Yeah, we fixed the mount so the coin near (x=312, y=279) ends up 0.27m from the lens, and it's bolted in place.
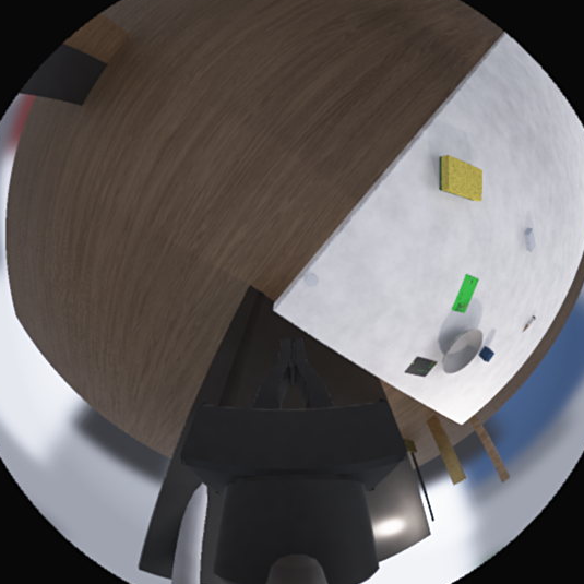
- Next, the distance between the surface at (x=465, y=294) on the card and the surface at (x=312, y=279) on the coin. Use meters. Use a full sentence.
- A straight line from the surface at (x=465, y=294) on the card to the surface at (x=312, y=279) on the coin would be 0.279m long.
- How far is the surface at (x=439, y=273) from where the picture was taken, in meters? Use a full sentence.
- The surface at (x=439, y=273) is at a depth of 0.265m.
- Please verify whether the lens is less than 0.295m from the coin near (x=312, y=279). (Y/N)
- Y
